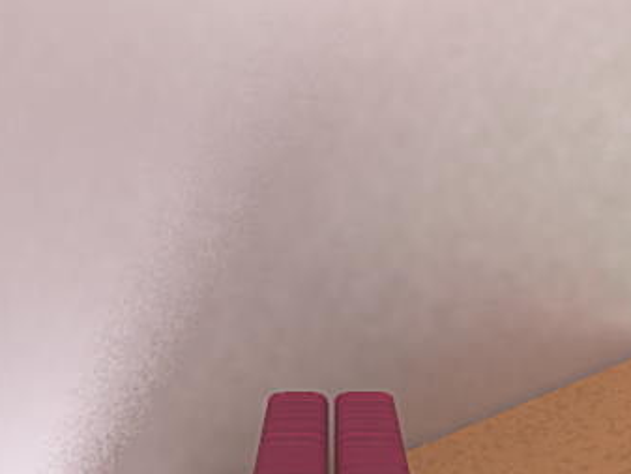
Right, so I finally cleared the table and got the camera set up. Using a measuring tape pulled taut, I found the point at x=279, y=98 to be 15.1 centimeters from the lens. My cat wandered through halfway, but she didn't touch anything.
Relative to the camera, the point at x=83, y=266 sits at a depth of 16.4 centimeters.
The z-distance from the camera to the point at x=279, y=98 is 15.1 centimeters.
